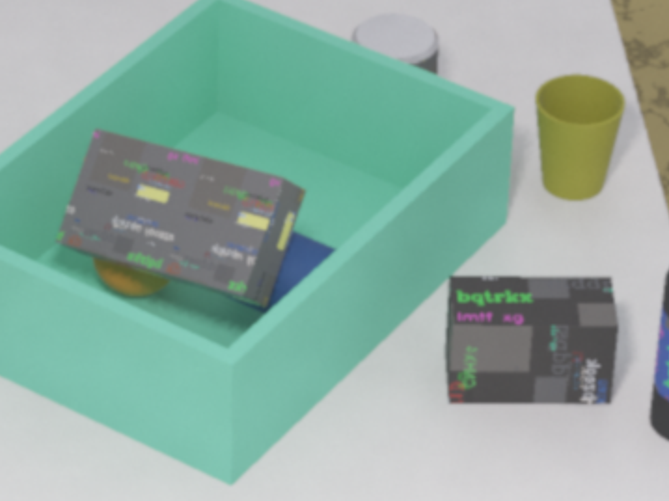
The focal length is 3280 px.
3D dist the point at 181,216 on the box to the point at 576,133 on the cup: 1.2 ft.
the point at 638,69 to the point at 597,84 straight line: 4.6 ft.
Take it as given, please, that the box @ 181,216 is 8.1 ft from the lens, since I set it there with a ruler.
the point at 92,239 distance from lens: 8.2 ft.
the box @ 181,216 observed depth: 8.1 ft.
